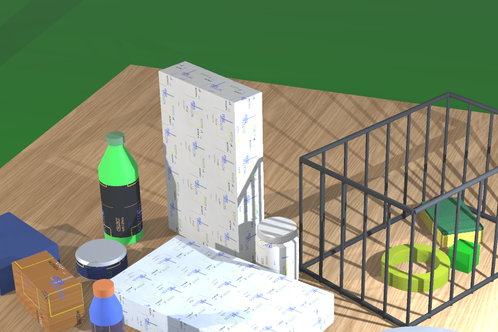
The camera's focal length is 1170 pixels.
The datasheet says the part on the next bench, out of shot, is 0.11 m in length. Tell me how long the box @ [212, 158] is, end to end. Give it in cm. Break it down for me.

Depth ≈ 191.8 cm
Edges: (209, 71), (213, 248)
Size in pixels = √((213 - 209)² + (248 - 71)²) = 177 px
Real size = depth × size in pixels / focal length = 191.8 × 177 / 1170 = 29.0 cm
